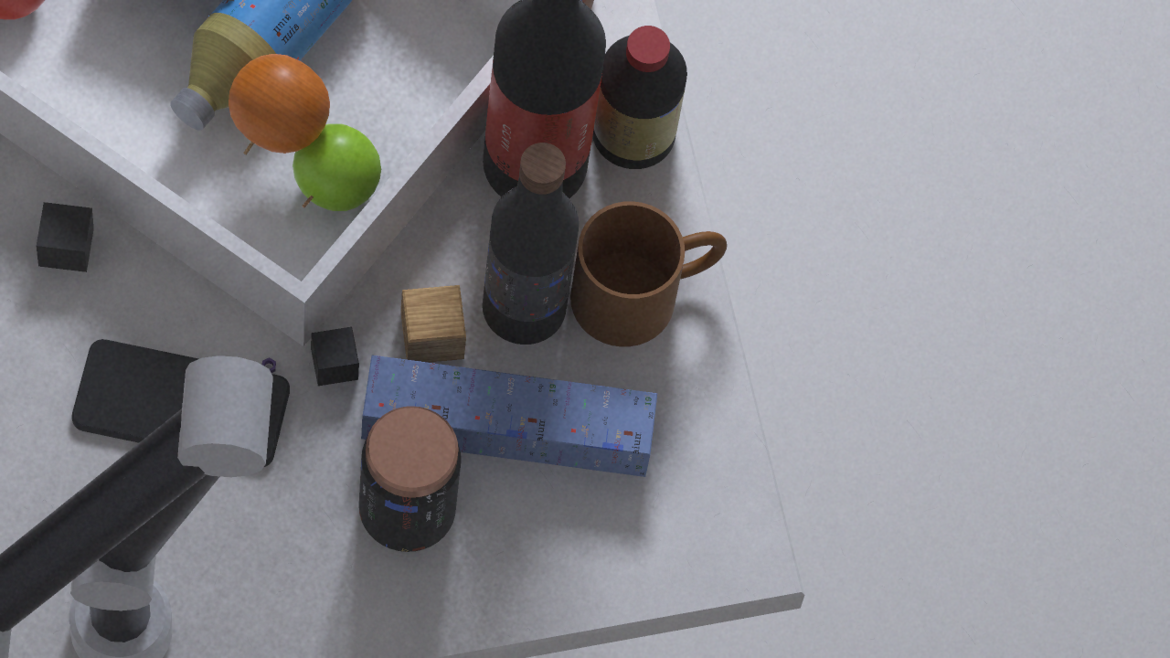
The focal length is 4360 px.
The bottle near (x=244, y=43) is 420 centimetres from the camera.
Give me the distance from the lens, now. 420 centimetres
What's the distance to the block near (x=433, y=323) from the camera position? About 414 centimetres
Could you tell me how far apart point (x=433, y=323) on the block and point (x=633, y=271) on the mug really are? About 22 centimetres
